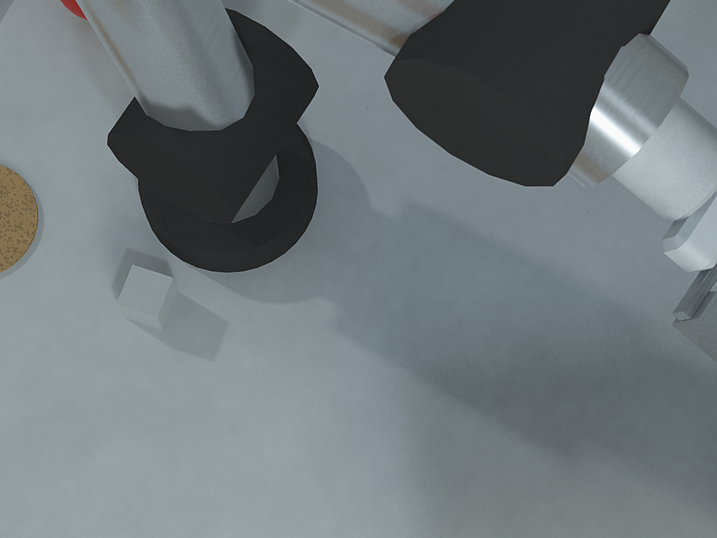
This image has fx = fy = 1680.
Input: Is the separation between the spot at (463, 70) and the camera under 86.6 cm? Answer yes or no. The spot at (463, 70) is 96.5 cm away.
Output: No.
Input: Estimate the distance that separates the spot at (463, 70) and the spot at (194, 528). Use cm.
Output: 66.7 cm.
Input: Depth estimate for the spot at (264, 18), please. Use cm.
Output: 166.2 cm.
